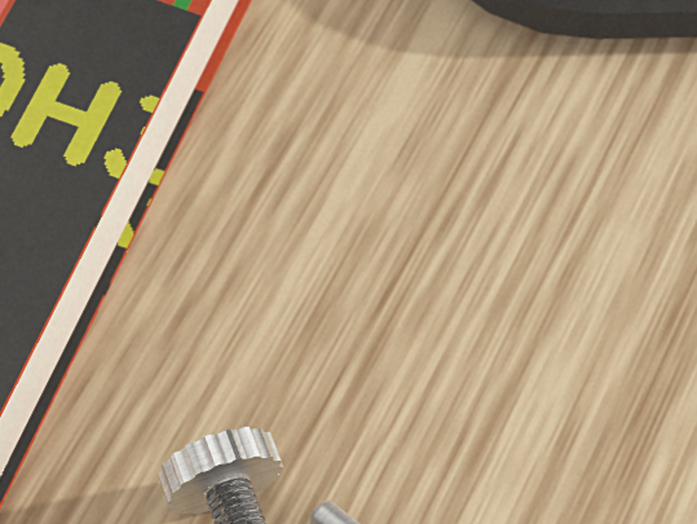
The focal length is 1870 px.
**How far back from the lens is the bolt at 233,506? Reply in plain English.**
About 22.1 centimeters from the camera.

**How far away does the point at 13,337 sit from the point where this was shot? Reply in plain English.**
The camera is 22.1 centimeters from the point at 13,337.

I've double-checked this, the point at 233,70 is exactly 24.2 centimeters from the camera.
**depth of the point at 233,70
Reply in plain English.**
Based on your figure, 24.2 centimeters.

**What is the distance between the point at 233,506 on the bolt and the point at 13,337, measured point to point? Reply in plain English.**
I get 3 centimeters.

